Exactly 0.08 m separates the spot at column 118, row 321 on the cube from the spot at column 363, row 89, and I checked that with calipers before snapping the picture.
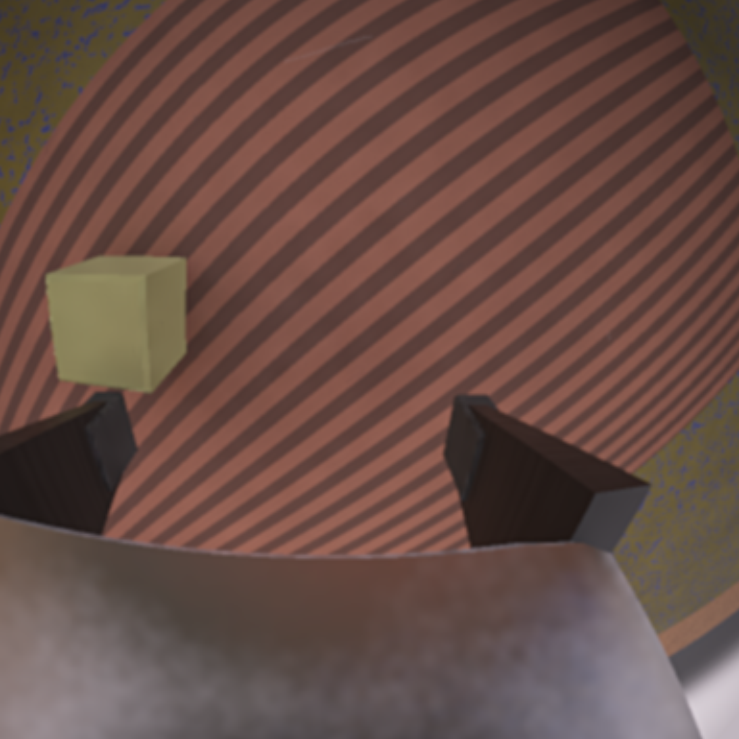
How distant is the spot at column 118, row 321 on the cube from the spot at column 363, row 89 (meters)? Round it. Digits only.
0.08
